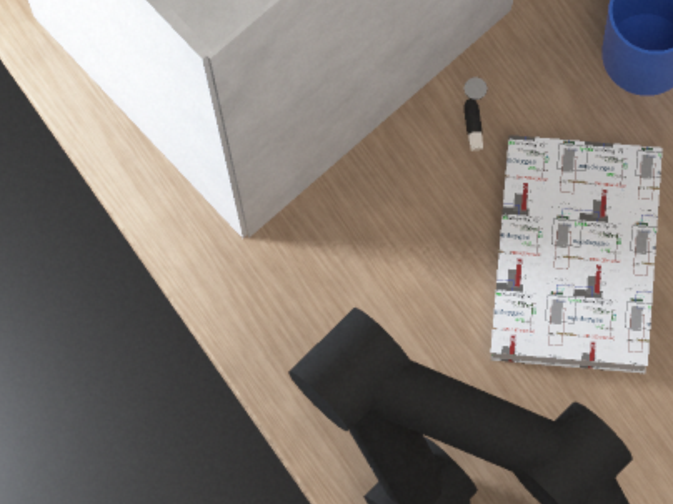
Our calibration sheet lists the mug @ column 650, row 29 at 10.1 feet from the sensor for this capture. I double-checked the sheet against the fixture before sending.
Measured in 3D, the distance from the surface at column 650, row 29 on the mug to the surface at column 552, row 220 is 0.8 feet.
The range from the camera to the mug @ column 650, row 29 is 10.1 feet.
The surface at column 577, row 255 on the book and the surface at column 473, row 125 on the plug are 0.6 feet apart.
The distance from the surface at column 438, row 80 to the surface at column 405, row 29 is 0.7 feet.
